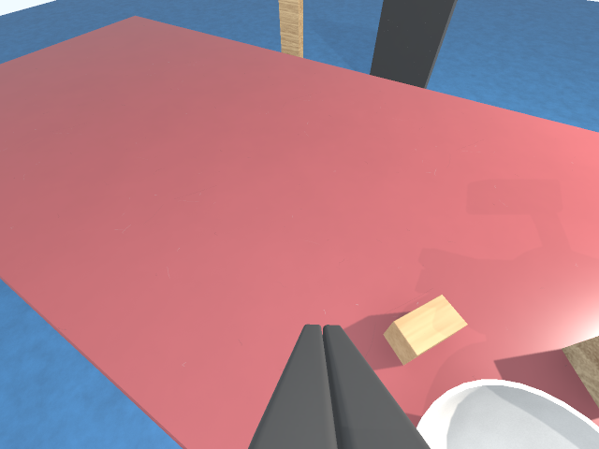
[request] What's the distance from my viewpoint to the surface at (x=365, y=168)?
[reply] 35.2 cm.
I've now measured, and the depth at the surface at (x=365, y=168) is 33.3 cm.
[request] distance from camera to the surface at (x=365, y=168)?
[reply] 33.3 cm.
